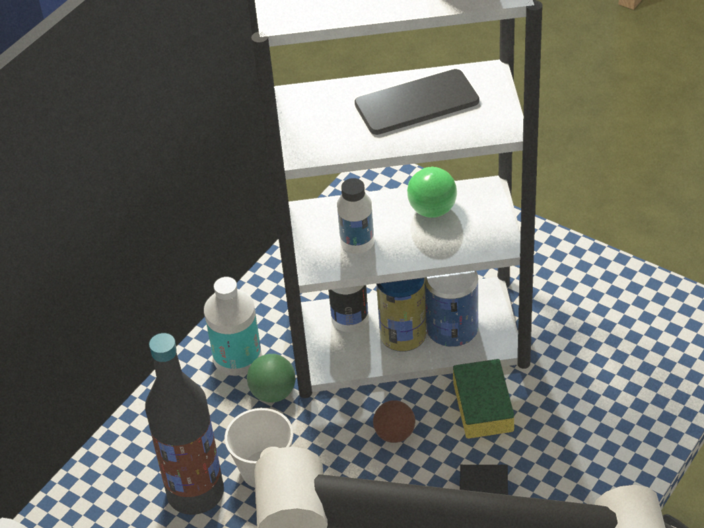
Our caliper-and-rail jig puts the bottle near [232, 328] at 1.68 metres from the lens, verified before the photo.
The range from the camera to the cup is 1.65 metres.
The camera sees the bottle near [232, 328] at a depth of 1.68 metres.
